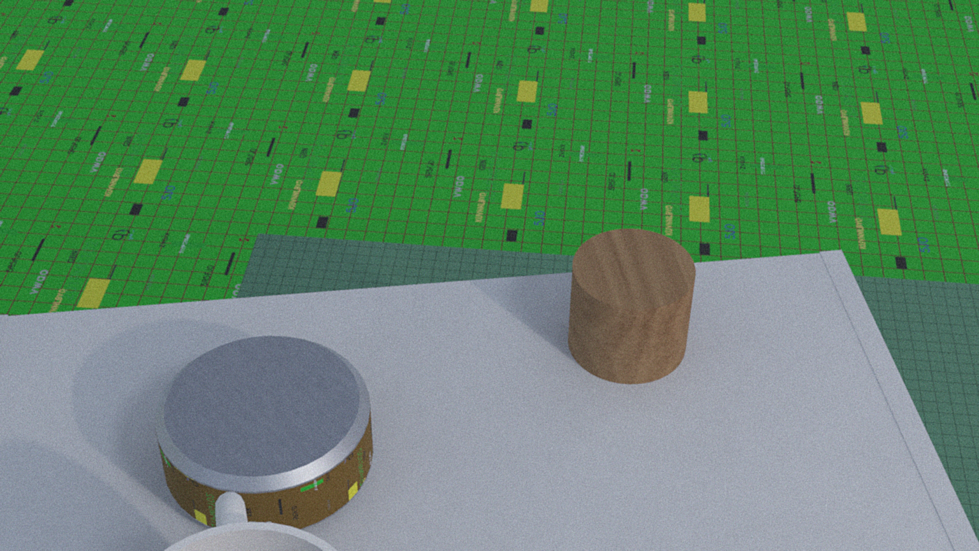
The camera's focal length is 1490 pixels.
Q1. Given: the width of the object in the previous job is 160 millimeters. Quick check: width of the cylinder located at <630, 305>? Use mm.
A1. 52 millimeters

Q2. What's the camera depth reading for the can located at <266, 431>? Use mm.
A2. 578 millimeters

